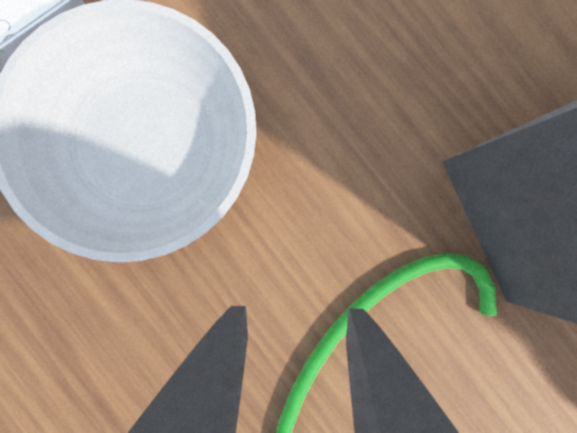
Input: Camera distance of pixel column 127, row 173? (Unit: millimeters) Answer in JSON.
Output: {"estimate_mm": 139}
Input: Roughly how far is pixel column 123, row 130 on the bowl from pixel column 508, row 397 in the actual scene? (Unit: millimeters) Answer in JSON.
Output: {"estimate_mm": 186}
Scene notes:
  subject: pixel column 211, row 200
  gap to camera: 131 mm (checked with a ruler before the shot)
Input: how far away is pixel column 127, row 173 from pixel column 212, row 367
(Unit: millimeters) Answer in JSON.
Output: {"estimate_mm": 98}
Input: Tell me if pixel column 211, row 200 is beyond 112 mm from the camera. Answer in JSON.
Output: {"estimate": true}
